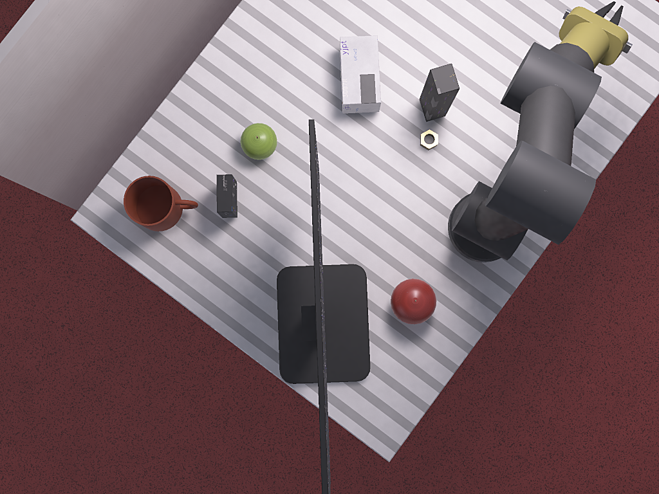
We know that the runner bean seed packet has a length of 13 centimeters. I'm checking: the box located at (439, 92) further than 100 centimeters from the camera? Yes.
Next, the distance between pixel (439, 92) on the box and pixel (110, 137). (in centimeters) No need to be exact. 87 centimeters.
